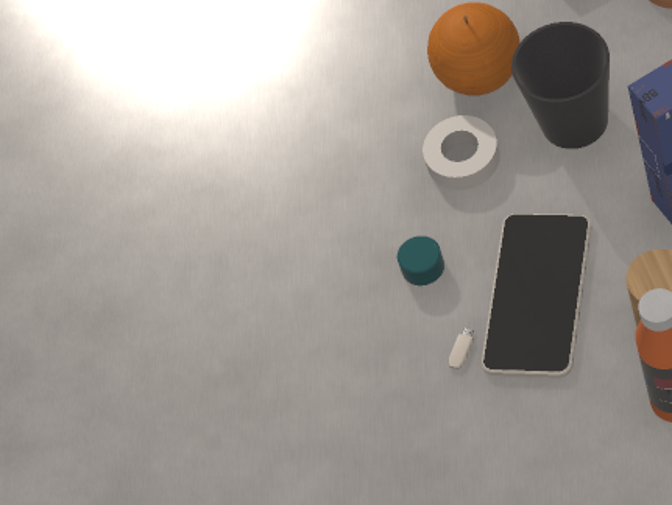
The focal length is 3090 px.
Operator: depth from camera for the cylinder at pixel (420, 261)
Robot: 2.54m
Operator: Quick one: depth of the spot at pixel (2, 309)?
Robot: 2.62m
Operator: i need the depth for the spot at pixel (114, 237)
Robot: 2.64m
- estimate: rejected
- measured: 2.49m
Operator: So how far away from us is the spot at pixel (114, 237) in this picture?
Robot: 2.49m
